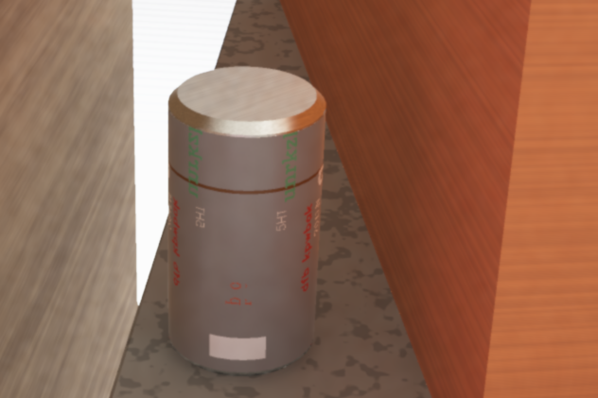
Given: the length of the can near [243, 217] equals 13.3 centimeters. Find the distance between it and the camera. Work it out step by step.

True size ≈ 13.3 cm (given)
Edges: (246, 67), (246, 375)
Size in the image = 375 − 67 = 308 px
Focal length ≈ 1320 px
Depth = focal length × true size / size in the image = 1320 × 13.3 / 308 = 57.0 cm
